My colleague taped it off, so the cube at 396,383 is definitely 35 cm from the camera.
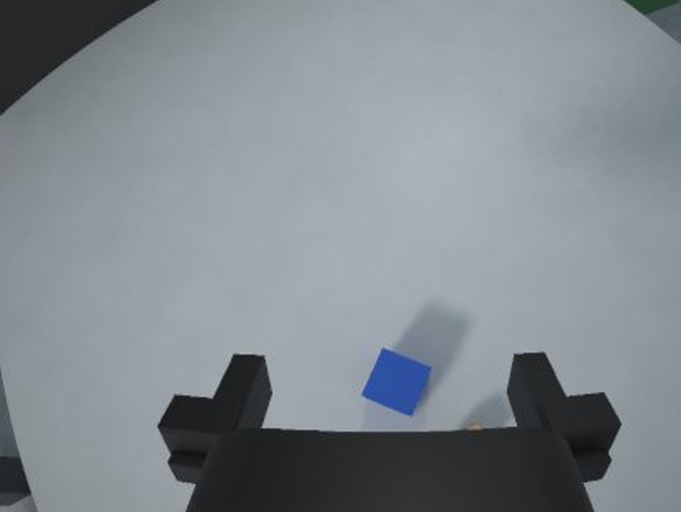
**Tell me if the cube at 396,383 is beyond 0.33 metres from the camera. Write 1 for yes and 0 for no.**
1

